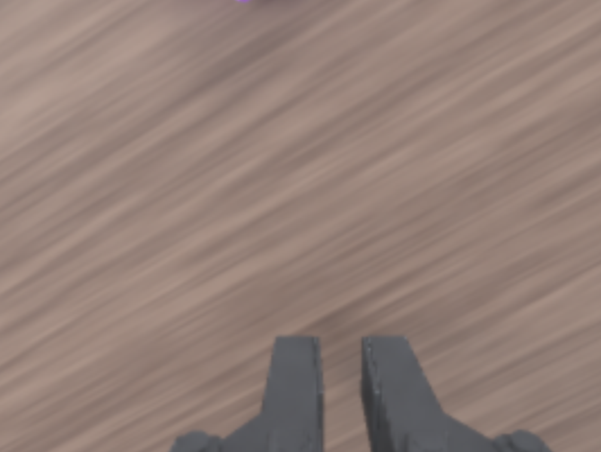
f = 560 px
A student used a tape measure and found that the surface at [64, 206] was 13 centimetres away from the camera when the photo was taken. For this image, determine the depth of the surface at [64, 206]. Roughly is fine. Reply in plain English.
Along the camera's viewing axis, the surface at [64, 206] is 13 centimetres out.
